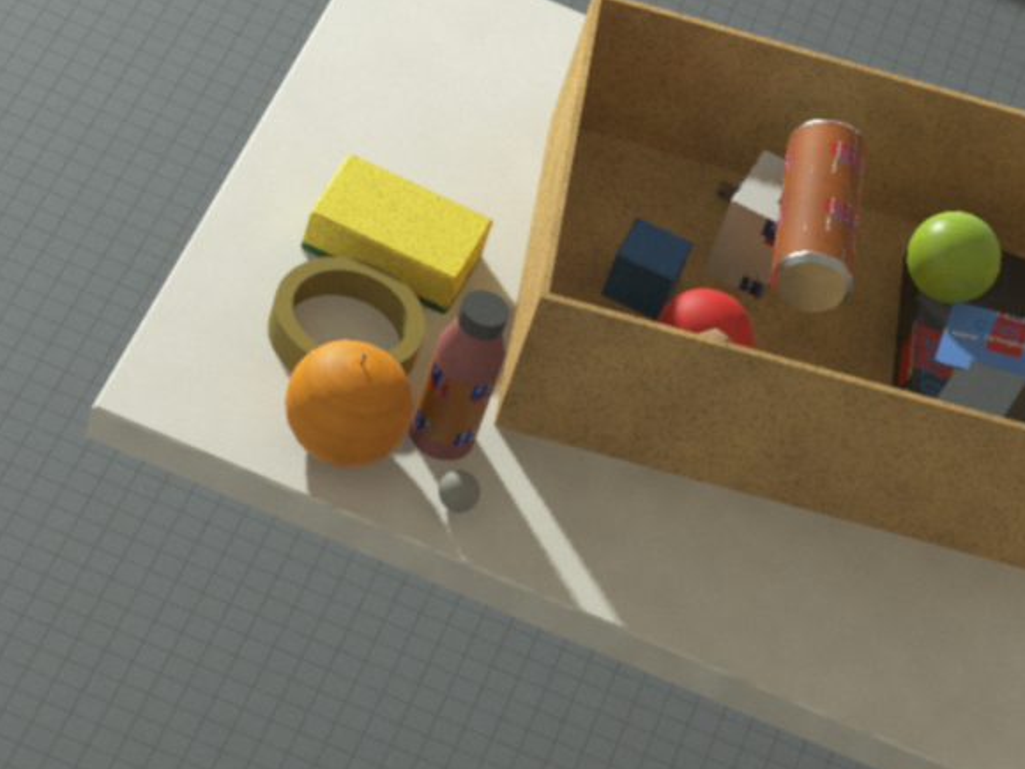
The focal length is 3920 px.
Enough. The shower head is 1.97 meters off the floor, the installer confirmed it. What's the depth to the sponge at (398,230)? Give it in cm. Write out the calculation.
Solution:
Actual span ≈ 10.9 cm
Opposite edges: (320, 198), (472, 269)
Span in the image = √((472 − 320)² + (269 − 198)²) = 168 px
Depth = focal length × actual span / span in the image = 3920 × 10.9 / 168 = 254.3 cm
